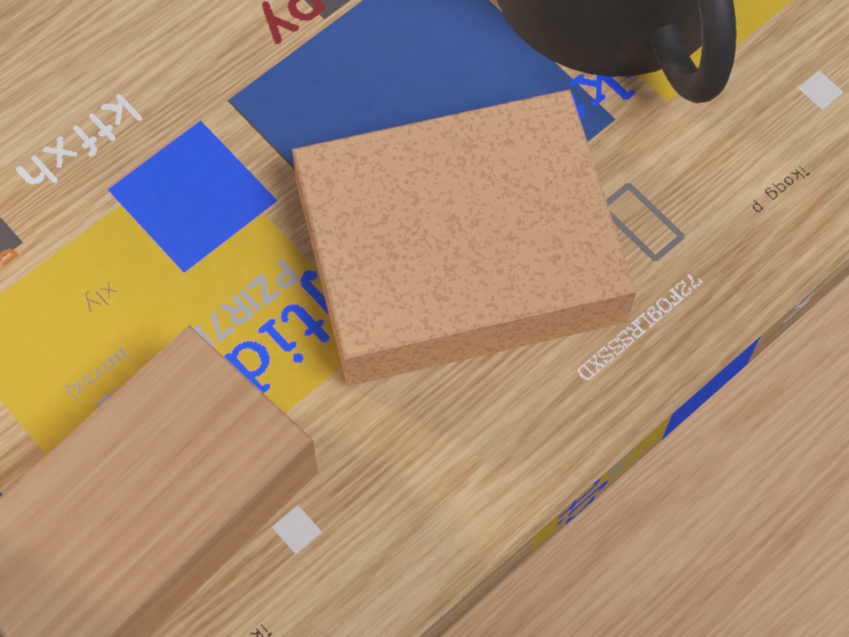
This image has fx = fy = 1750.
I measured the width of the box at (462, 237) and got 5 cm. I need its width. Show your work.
Actual size = 5.0 cm (from the question)
So the width is 5.0 cm.
